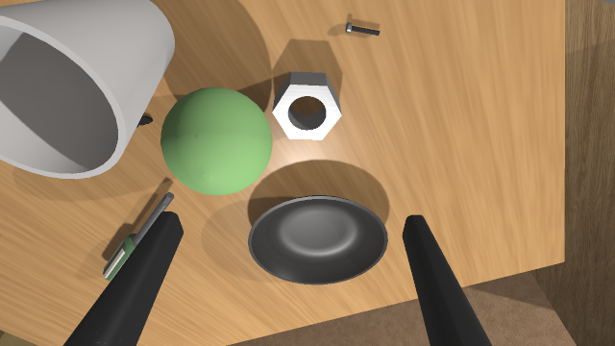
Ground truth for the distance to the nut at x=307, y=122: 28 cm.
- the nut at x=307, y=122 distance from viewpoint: 28 cm
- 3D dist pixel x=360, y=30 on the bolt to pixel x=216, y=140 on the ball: 13.4 cm
